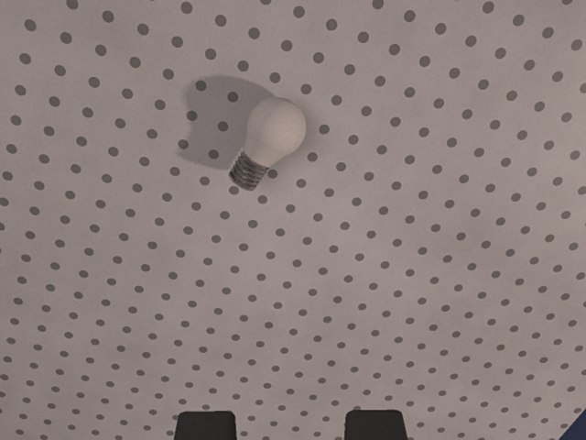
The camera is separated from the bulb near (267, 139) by 0.23 meters.
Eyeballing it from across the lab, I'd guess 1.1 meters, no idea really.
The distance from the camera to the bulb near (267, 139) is 0.23 meters.
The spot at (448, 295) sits 0.3 meters from the camera.
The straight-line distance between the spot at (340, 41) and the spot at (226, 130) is 0.06 meters.
